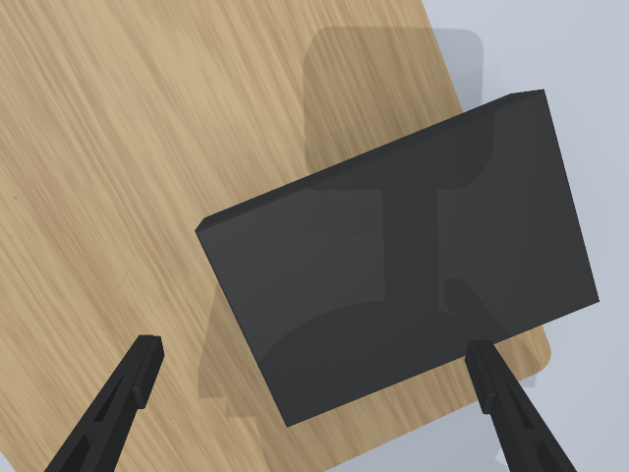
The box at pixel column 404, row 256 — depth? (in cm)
Depth: 16.3 centimeters.
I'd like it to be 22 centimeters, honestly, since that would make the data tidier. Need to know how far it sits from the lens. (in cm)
Maybe 16.3 centimeters.
